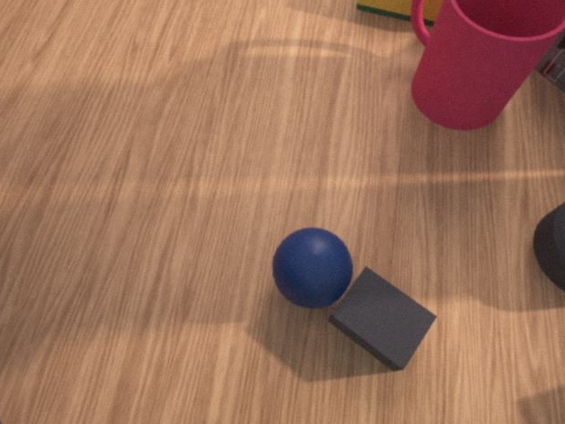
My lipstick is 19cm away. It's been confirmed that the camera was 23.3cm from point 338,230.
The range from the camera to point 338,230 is 23.3cm.
